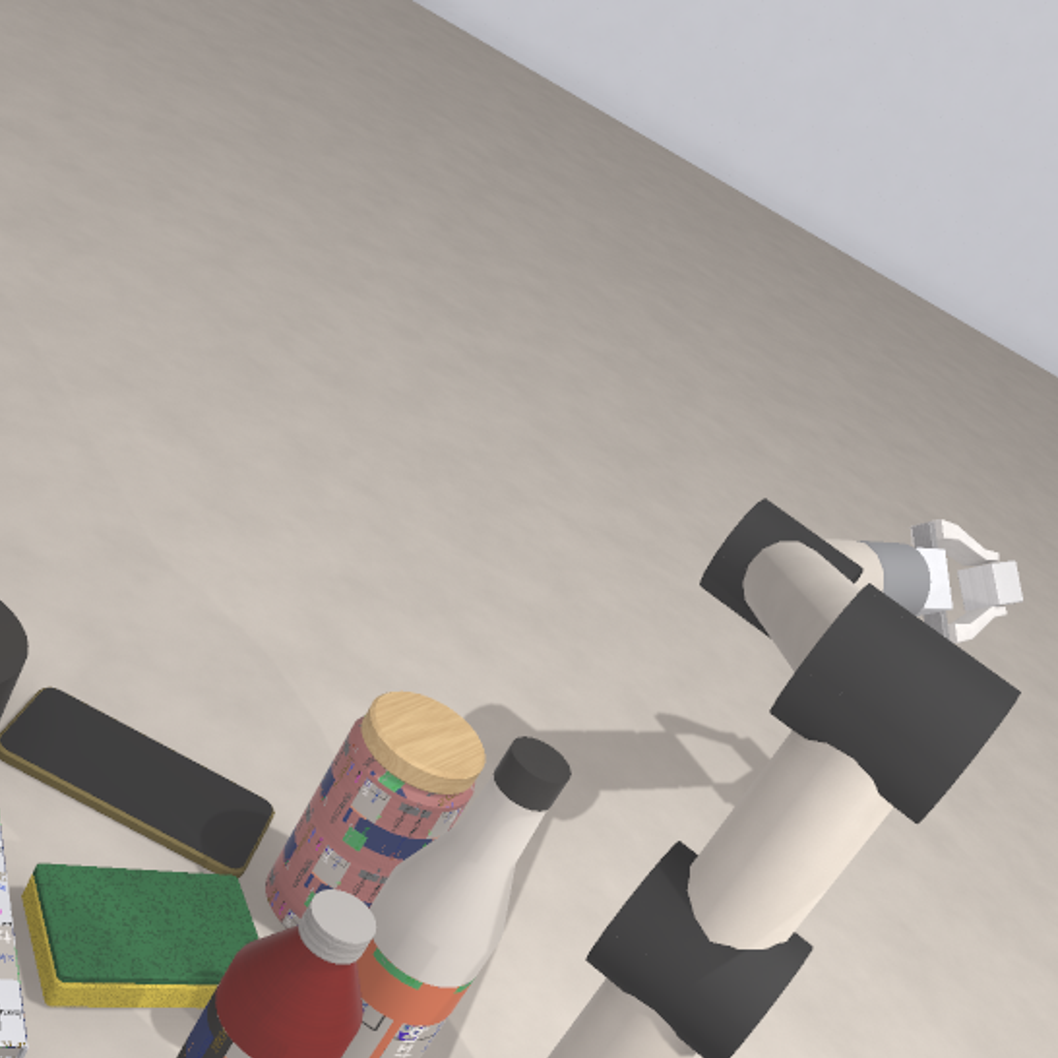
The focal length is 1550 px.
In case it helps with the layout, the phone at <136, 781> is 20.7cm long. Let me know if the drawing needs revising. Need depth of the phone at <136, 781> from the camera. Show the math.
Actual size ~ 20.7 cm (from the question)
Edges: (16, 717), (256, 844)
Size in pixels = sqrt((256 - 16)**2 + (844 - 717)**2) = 272 px
Depth = focal length * actual size / size in pixels = 1550 * 20.7 / 272 = 118.0 cm
